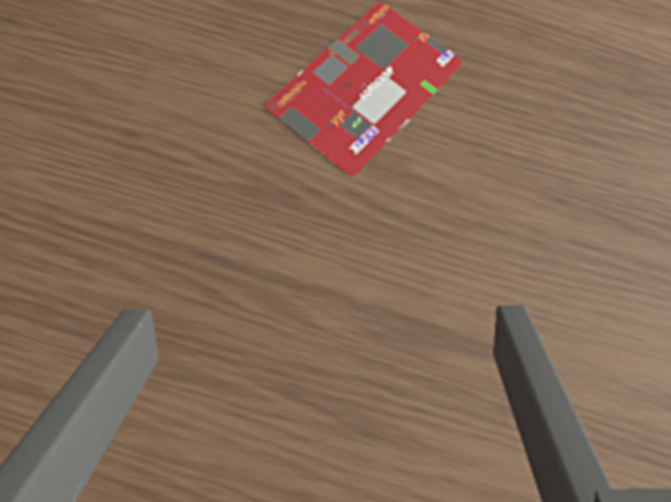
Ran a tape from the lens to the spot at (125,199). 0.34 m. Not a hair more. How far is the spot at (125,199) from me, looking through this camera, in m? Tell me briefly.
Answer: It's 0.34 m.
